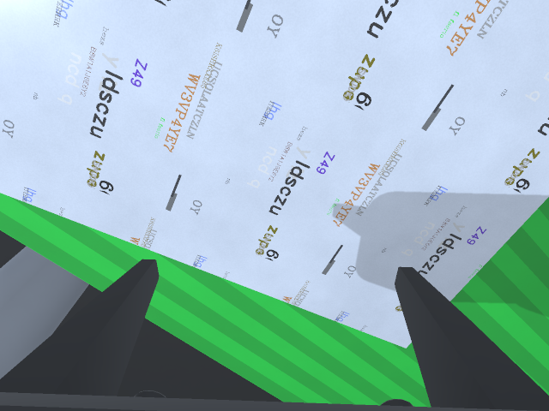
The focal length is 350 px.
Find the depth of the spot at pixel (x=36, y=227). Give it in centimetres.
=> 20.2 cm
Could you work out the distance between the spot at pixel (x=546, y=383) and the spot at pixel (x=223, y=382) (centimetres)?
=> 128.1 cm
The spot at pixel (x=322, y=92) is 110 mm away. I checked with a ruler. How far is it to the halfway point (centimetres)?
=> 5.5 cm
